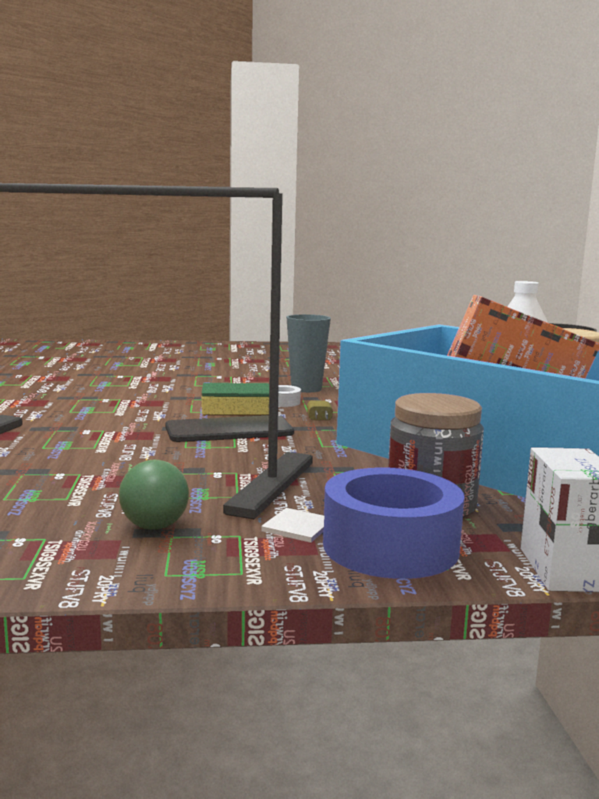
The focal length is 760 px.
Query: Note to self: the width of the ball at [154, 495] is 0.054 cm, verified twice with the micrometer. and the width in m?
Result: It looks closer to 0.054 m, so I'd double-check that 0.054 cm.
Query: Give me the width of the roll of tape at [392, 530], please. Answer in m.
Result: The roll of tape at [392, 530]: about 0.103 m.
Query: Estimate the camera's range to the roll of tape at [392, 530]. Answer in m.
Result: I'd say 0.546 m.
